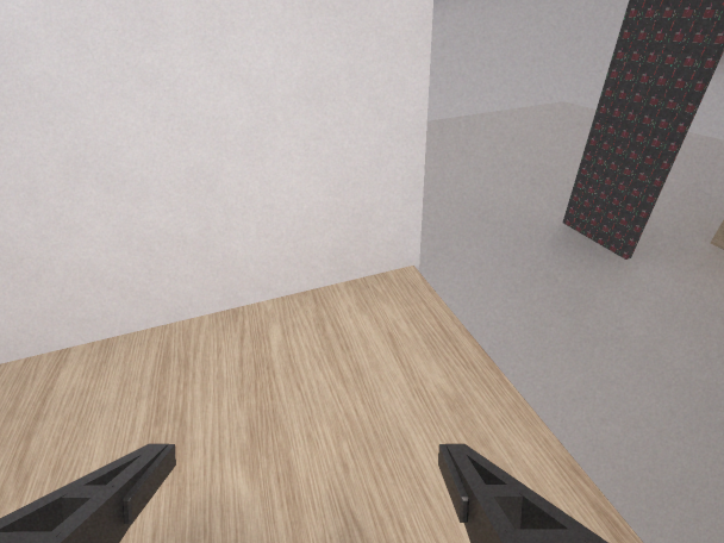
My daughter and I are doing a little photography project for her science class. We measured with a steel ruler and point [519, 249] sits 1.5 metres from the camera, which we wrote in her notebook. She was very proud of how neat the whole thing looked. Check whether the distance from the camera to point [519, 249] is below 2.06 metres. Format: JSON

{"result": true}

